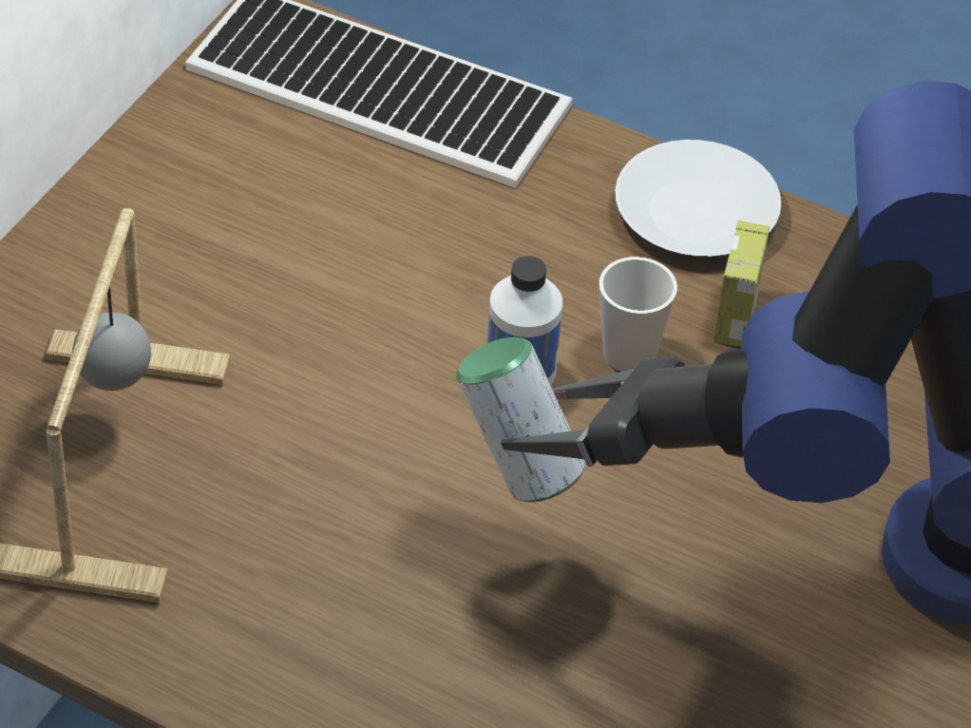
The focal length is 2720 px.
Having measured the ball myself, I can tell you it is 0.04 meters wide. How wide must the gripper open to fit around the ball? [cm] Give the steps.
Real size ≈ 4.0 cm (your figure)
There's nothing to calculate: the width is 4.0 cm.
